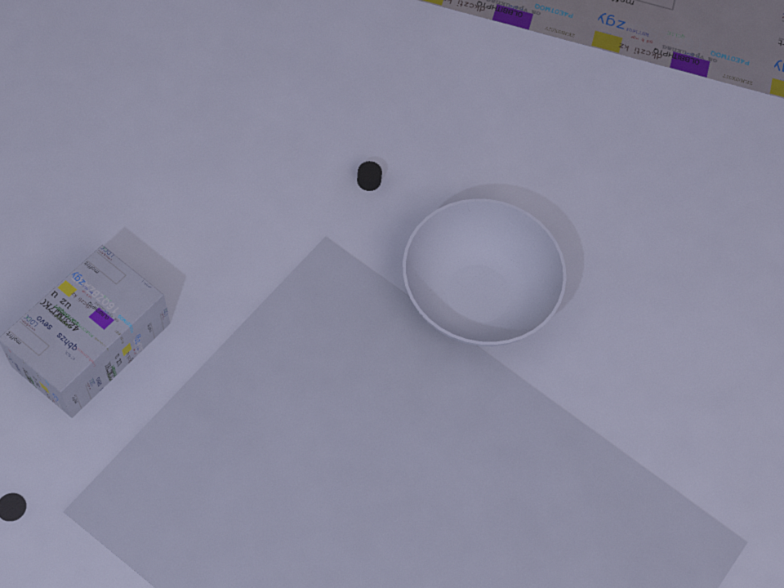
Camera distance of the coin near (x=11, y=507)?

It's 111.7 cm away.

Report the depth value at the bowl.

I'd say 126.3 cm.

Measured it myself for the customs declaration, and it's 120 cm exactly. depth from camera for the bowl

The stated value is 120 cm.

